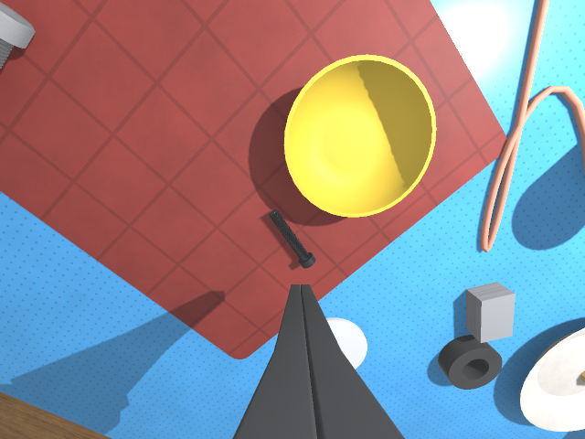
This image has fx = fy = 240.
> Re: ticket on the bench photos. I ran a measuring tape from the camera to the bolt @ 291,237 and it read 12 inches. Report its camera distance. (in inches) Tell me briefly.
The z-distance from the camera to the bolt @ 291,237 is 12 inches.
